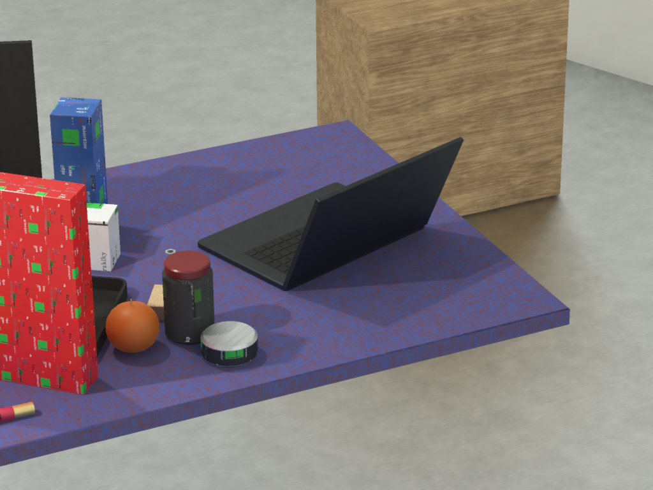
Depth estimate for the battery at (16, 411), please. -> Approximately 3.02 metres.
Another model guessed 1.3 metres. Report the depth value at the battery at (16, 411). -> I'd say 3.02 metres.
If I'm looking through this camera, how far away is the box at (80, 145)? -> Roughly 3.43 metres from the viewpoint.
